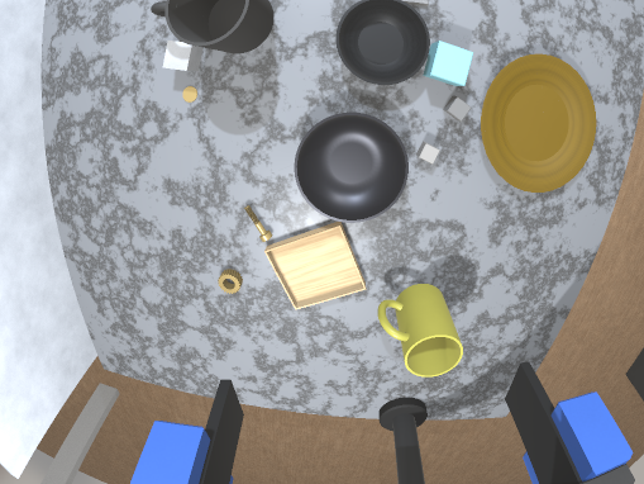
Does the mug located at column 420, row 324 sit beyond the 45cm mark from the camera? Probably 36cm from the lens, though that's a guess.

No.

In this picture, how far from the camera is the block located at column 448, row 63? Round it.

29cm.

